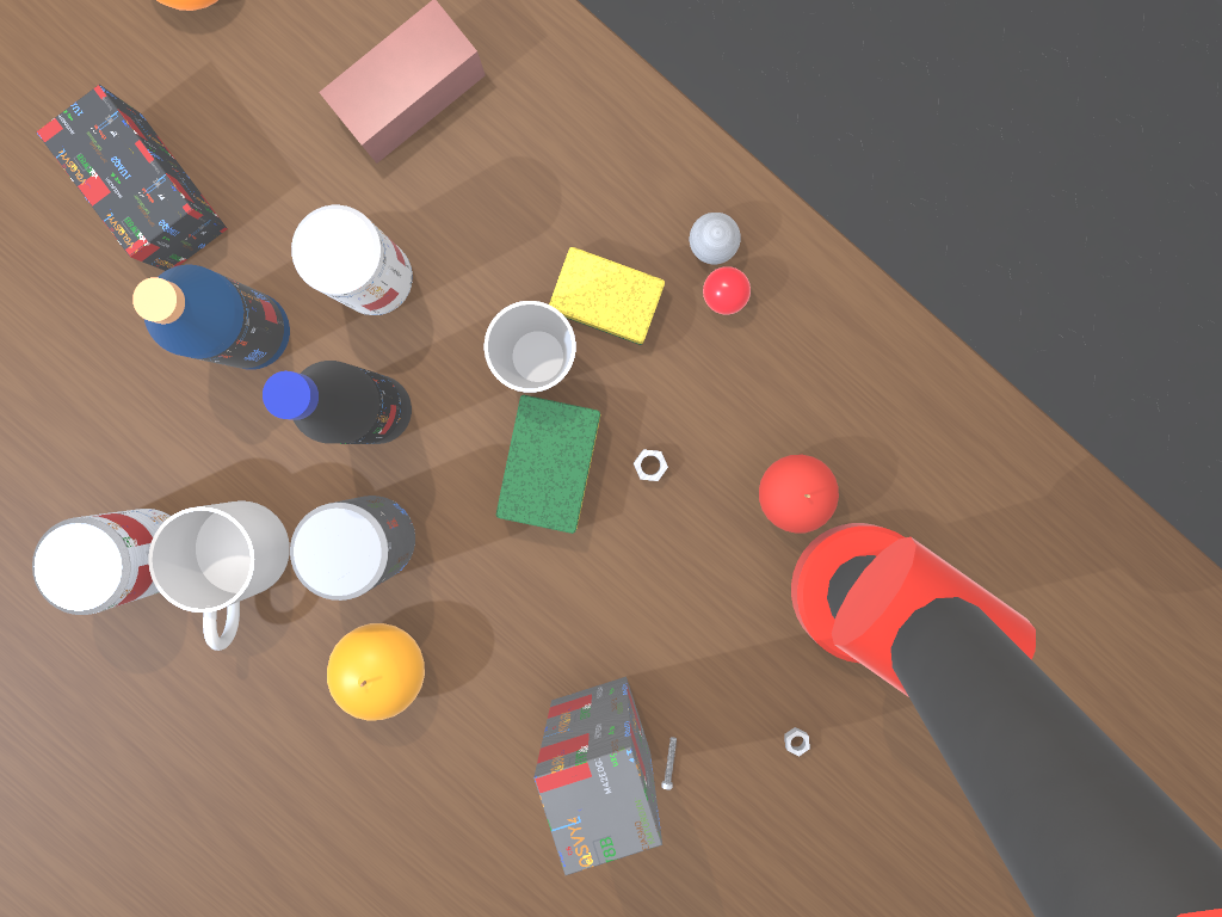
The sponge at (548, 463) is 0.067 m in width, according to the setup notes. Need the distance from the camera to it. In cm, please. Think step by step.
Real size = 6.7 cm, as given
Endpoints: (509, 456), (588, 472)
Apparent size = √((588 - 509)² + (472 - 456)²) = 81 px
Focal length ≈ 950 px
Depth = focal length × real size / apparent size = 950 × 6.7 / 81 = 78.6 cm
